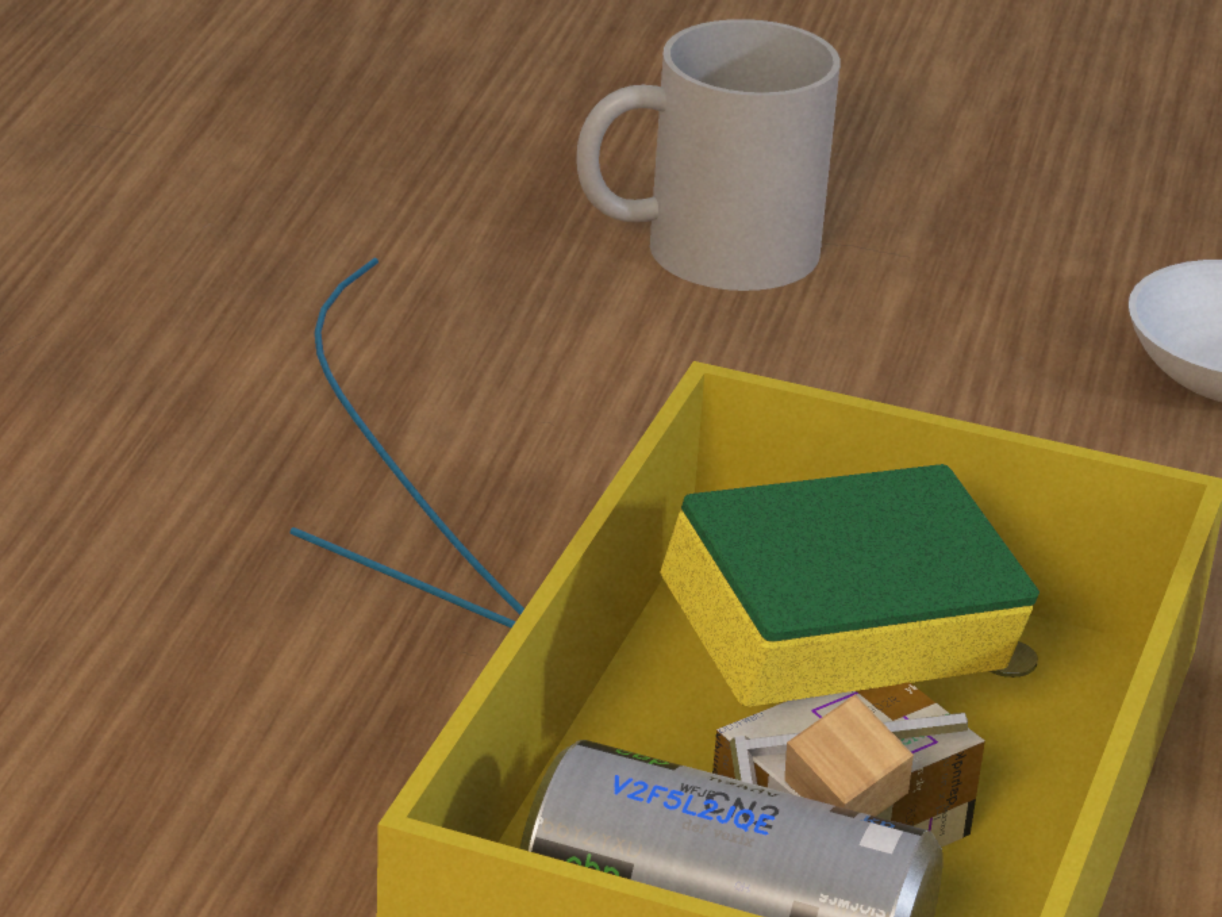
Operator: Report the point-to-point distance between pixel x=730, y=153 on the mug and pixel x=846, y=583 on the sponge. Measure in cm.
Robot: 34.8
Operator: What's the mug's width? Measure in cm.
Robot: 10.9
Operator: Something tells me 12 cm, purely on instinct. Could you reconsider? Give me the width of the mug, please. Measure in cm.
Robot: 10.9
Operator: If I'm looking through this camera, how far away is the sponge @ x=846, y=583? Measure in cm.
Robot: 103.3
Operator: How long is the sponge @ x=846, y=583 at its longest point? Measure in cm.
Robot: 11.5
